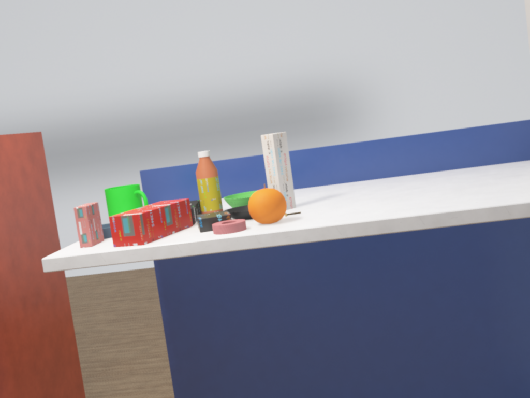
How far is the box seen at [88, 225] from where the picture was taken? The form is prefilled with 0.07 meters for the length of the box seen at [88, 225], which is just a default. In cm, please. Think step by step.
Actual size ≈ 9.3 cm
Endpoints: (85, 204), (92, 247)
Apparent size = √((92 − 85)² + (247 − 204)²) = 44 px
Focal length ≈ 760 px
Depth = focal length × actual size / apparent size = 760 × 9.3 / 44 = 160.6 cm
